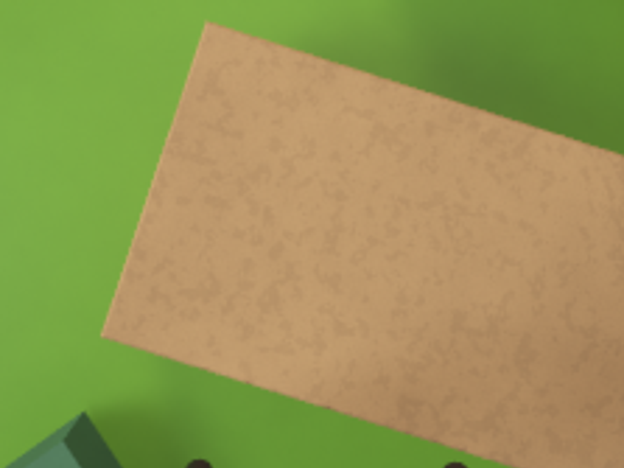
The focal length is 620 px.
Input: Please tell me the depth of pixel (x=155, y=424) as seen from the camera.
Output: Roughly 21 centimeters
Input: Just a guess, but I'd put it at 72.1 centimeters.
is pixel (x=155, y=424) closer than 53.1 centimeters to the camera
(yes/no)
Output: Yes
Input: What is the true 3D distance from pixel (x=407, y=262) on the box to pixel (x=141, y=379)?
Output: Roughly 10.2 centimeters
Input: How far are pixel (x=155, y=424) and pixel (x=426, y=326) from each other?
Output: Roughly 10.1 centimeters
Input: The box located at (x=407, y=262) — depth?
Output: Roughly 15.8 centimeters
